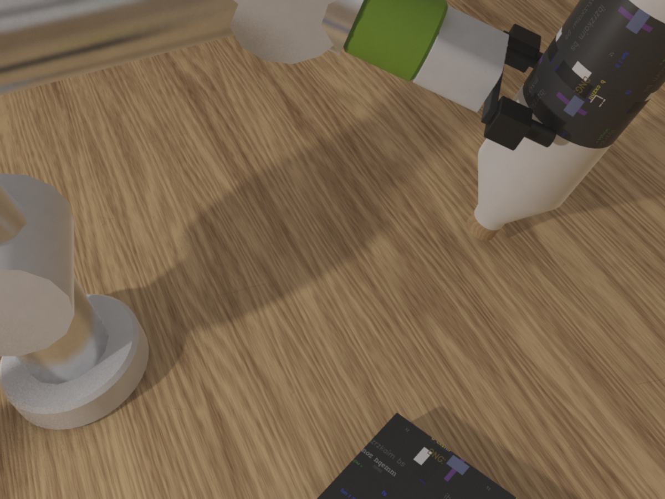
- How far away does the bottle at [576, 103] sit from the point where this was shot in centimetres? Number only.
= 60.2
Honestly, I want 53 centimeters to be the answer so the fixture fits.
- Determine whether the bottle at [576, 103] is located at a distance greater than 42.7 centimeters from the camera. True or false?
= True.
